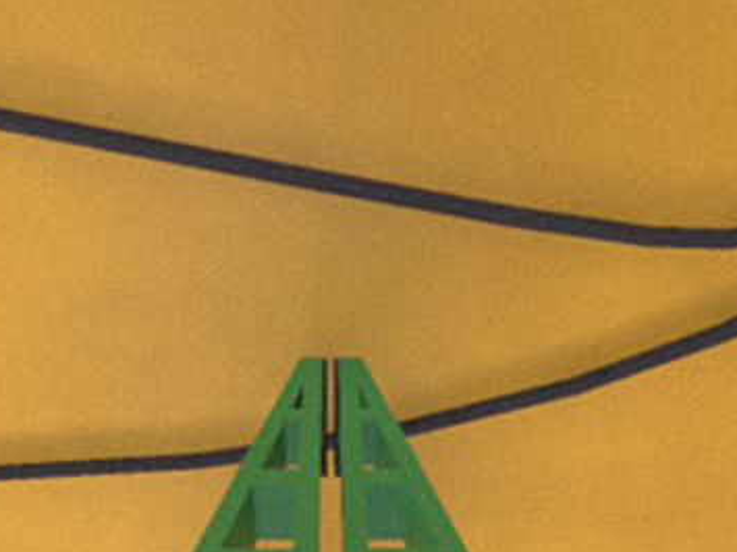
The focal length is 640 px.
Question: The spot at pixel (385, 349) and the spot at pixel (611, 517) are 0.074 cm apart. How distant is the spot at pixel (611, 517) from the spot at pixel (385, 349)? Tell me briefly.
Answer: 0.074 cm can't be right. It looks like about 0.074 m.

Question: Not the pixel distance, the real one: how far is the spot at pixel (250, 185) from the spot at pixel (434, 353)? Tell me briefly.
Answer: They're about 0.052 m apart.

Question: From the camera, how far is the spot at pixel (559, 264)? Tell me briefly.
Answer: 0.127 m or so.

